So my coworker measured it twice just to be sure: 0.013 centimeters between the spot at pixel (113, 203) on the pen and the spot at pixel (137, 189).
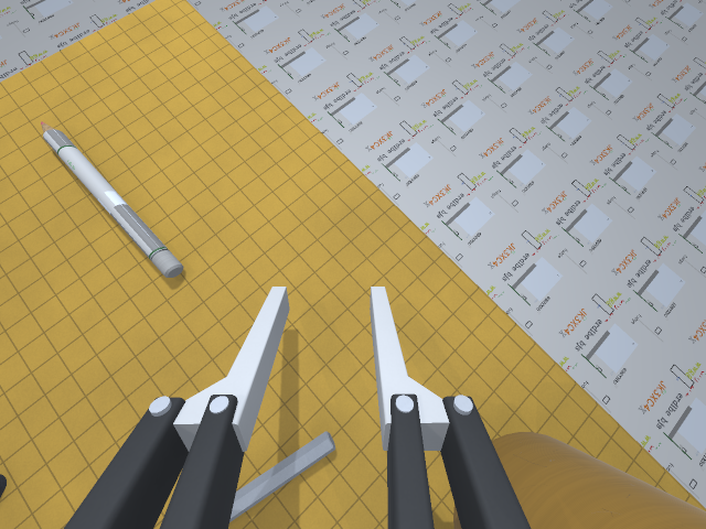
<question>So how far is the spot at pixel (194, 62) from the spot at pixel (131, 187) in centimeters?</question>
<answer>9.3 centimeters</answer>
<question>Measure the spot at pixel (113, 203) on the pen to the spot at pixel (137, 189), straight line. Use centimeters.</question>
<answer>About 1.7 centimeters, going by the photo. Is 0.013 centimeters a typo?</answer>
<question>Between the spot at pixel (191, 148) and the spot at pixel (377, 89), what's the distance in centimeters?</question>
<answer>97.5 centimeters</answer>
